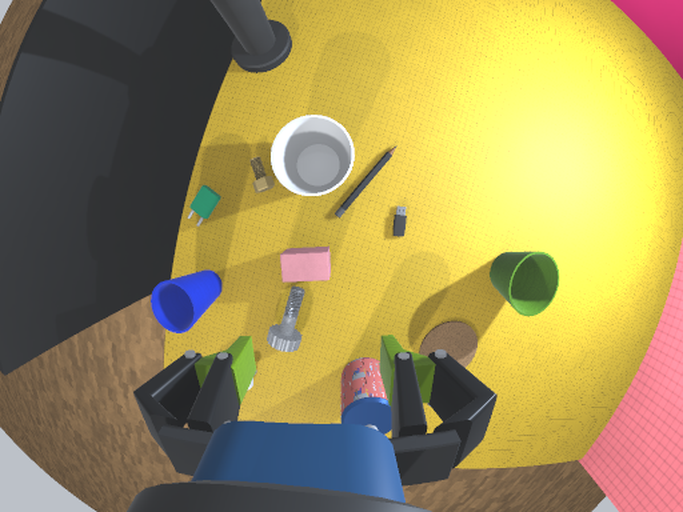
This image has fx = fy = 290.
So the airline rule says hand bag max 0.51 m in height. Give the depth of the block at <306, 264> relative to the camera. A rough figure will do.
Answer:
0.35 m
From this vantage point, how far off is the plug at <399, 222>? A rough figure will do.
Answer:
0.39 m
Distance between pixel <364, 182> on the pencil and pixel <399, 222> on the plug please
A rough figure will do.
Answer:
0.07 m
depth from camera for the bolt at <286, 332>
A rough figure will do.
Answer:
0.39 m
